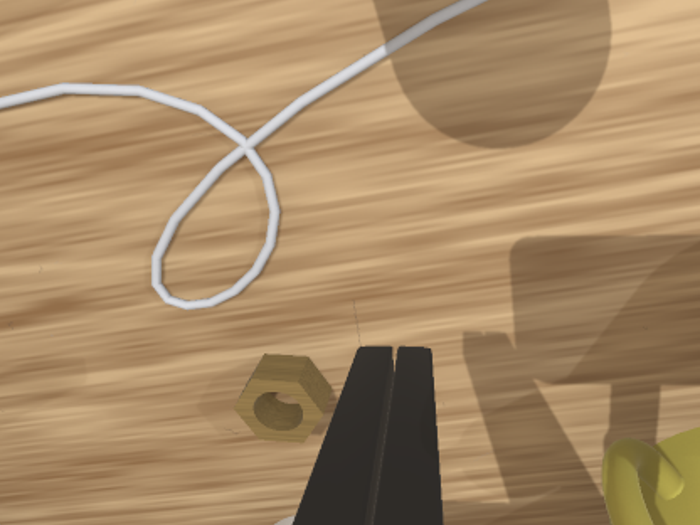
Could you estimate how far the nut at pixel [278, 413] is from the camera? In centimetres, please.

About 24.4 cm.

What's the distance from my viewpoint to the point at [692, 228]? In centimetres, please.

About 18.9 cm.

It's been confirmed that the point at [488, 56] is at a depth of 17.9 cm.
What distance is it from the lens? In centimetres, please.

17.9 cm.

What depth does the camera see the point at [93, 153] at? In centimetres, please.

About 21.7 cm.

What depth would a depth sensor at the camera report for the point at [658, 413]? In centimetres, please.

About 22.1 cm.

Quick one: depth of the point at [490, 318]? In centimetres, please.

About 21.7 cm.

